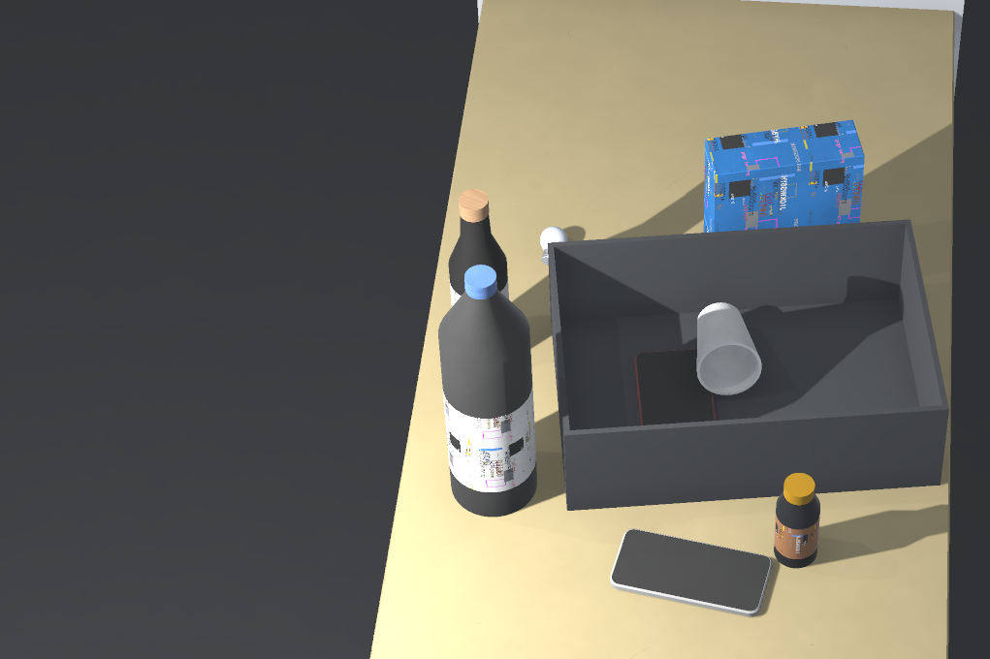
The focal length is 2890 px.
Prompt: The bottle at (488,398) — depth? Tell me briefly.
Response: About 2.78 metres from the camera.

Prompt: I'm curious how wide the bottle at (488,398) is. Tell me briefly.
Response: Probably around 0.09 metres.

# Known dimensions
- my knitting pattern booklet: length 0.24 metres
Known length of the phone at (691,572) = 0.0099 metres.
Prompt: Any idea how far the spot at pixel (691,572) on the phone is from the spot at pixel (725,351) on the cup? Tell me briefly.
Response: About 0.29 metres apart.

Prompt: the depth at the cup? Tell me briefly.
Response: 3.05 metres or so.

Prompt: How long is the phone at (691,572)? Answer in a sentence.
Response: About 0.15 metres, going by the photo. Is 0.0099 metres a typo?

